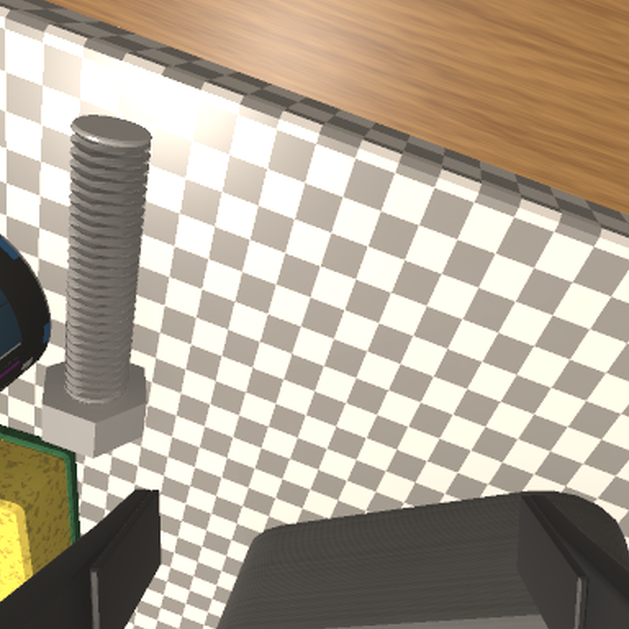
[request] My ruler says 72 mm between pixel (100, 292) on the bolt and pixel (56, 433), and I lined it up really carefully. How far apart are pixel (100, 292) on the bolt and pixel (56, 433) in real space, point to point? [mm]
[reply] 72 mm
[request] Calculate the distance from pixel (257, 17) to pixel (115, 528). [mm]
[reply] Roughly 1193 mm
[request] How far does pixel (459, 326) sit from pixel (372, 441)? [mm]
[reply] Roughly 74 mm
